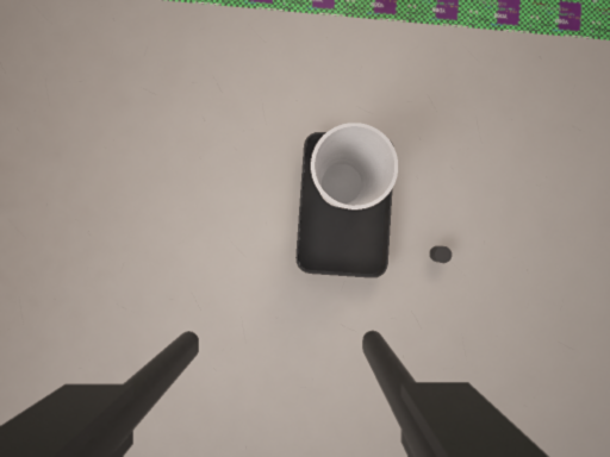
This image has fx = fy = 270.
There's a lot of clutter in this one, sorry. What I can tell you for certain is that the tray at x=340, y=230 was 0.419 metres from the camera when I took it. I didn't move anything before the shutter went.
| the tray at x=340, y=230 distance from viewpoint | 0.419 metres |
